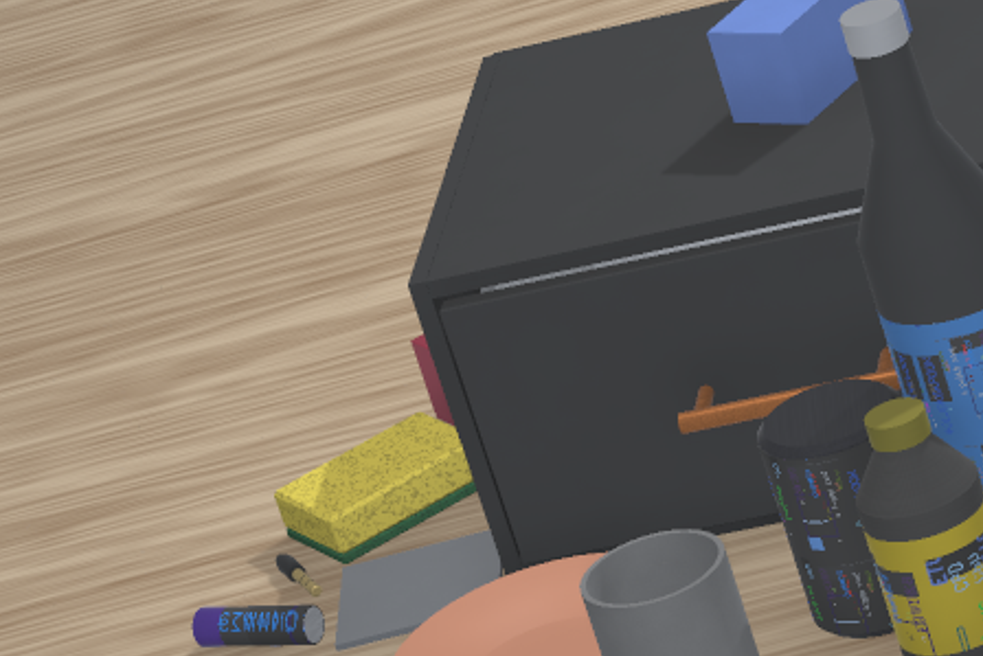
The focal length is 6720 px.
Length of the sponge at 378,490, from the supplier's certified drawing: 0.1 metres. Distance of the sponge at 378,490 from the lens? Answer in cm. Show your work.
Physical span = 10.0 cm (as stated)
Edge pixels: (292, 538), (458, 445)
Span in pixels = √((458 − 292)² + (538 − 445)²) = 190 px
Distance from the camera = focal length × physical span / span in pixels = 6720 × 10.0 / 190 = 353.7 cm
